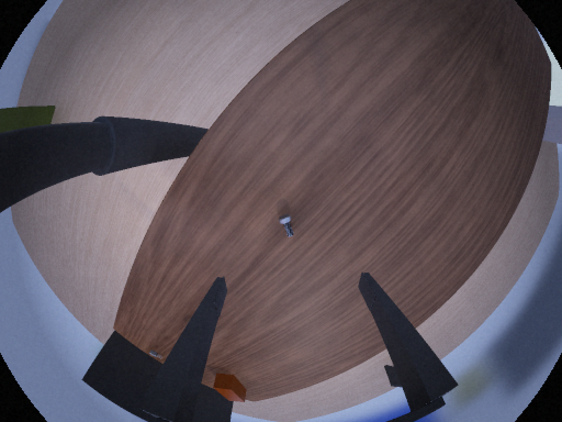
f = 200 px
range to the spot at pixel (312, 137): 206 mm
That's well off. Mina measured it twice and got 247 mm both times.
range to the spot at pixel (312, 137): 247 mm
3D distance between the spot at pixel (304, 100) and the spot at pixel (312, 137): 53 mm
